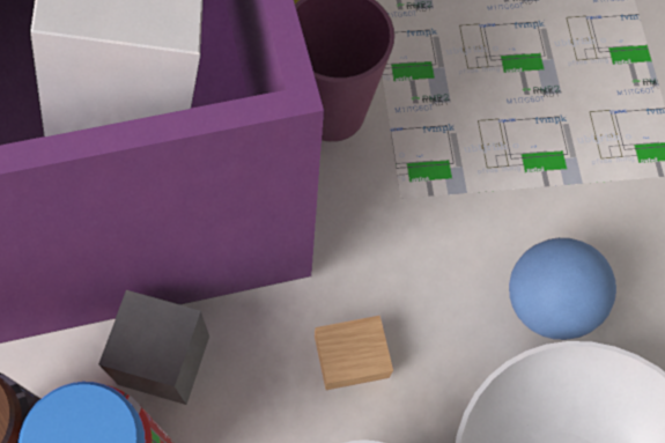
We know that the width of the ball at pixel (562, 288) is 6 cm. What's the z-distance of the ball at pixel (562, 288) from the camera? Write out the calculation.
True span = 6.0 cm (given)
Edges: (509, 288), (615, 288)
Apparent span = 615 - 509 = 106 px
Focal length ~ 810 px
Distance = focal length * true span / apparent span = 810 * 6.0 / 106 = 45.8 cm
